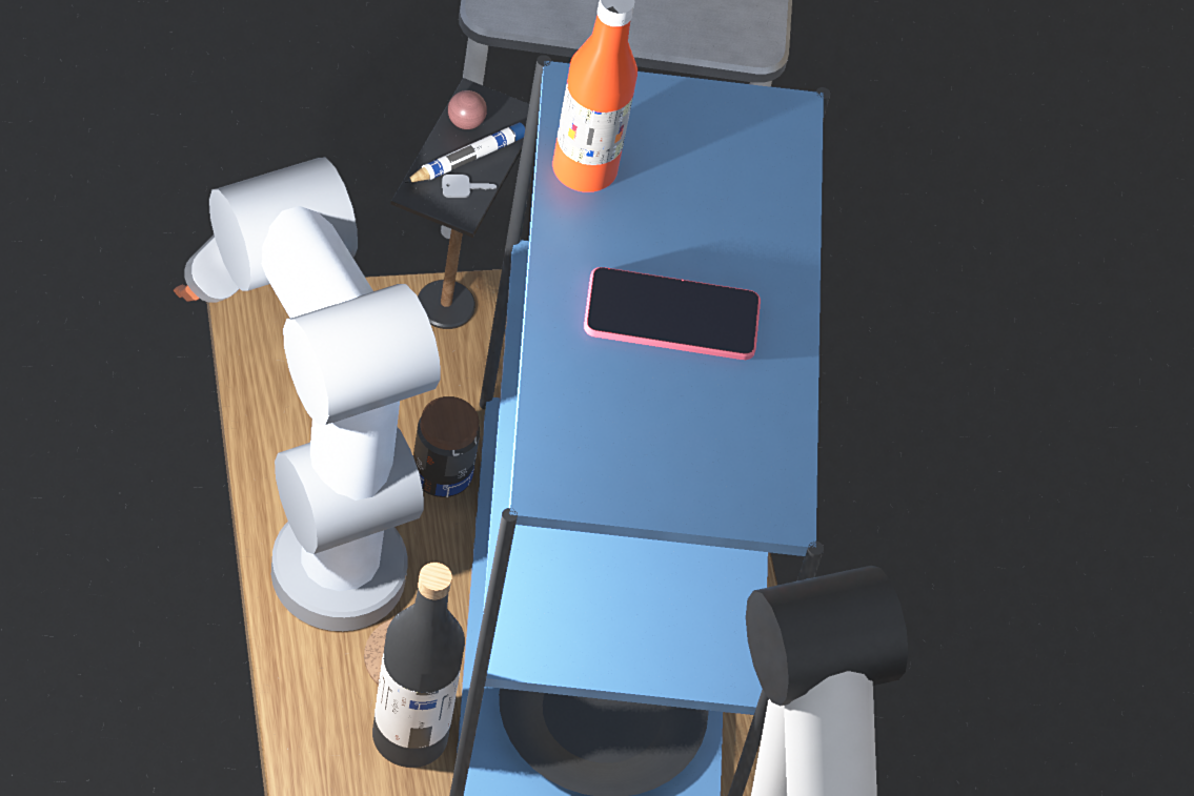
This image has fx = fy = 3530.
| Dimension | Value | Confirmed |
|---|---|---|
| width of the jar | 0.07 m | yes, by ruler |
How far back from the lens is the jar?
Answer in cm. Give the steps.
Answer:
Real size ≈ 7.0 cm (as stated)
Edge pixels: (416, 442), (475, 451)
Size in pixels = √((475 - 416)² + (451 - 442)²) = 60 px
Depth = focal length · real size / size in pixels = 3530 · 7.0 / 60 = 411.8 cm
